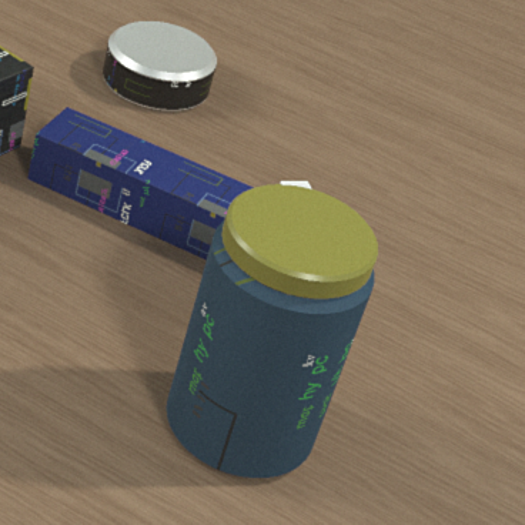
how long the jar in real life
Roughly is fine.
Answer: Somewhere around 16 centimeters.
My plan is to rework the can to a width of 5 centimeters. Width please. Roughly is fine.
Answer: Just about 8 centimeters.
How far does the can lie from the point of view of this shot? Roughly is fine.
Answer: Around 103 centimeters.
